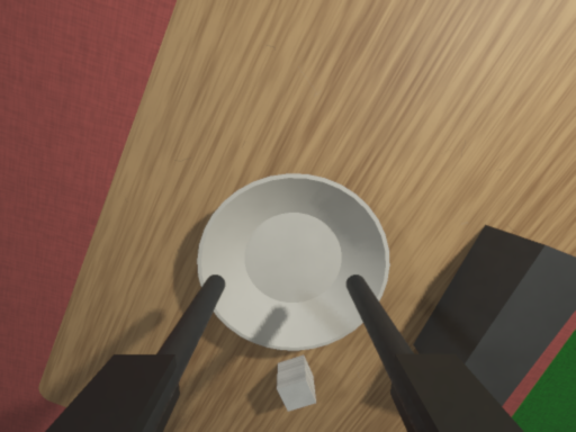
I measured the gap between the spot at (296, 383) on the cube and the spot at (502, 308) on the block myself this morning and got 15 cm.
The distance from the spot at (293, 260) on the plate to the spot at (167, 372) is 12 cm.
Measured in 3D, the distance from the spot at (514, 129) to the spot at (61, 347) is 39 cm.
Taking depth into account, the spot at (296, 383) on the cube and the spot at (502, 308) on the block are 15 cm apart.
